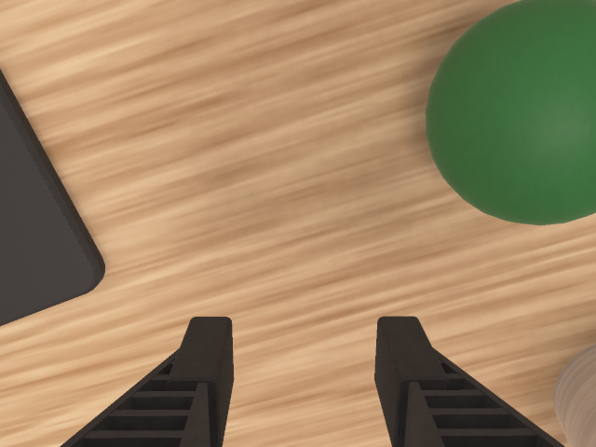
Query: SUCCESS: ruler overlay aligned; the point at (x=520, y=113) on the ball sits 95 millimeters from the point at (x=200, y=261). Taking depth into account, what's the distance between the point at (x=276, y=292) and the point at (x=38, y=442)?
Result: 96 millimeters.
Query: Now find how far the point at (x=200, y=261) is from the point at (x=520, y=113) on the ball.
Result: 95 millimeters.
